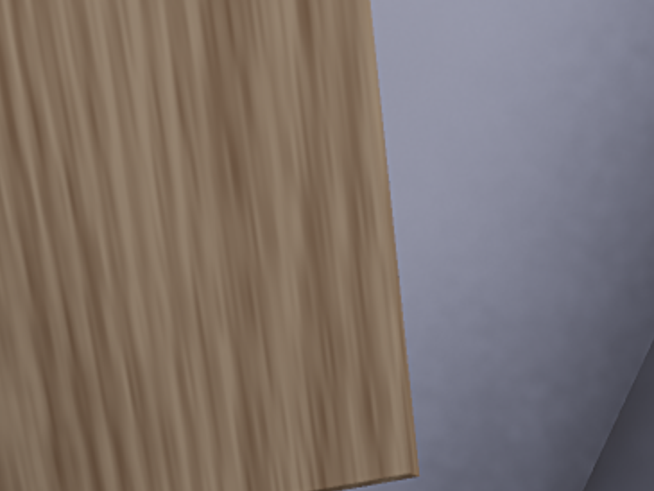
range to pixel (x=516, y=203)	163 mm.
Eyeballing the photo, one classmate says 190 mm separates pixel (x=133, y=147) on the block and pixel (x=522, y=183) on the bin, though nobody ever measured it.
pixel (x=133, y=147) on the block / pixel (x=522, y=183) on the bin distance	90 mm.
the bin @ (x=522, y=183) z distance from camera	162 mm.
